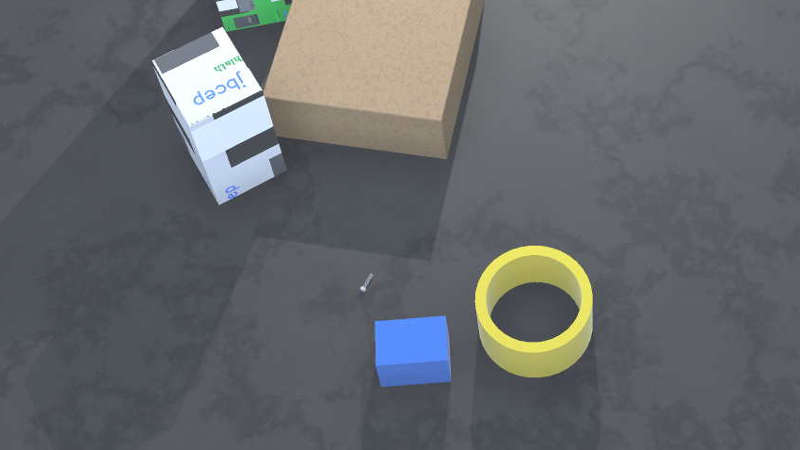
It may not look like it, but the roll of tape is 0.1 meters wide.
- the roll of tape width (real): 0.1 meters
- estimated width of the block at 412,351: 0.06 meters
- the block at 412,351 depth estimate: 1.41 meters
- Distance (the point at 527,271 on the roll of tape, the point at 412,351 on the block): 0.13 meters
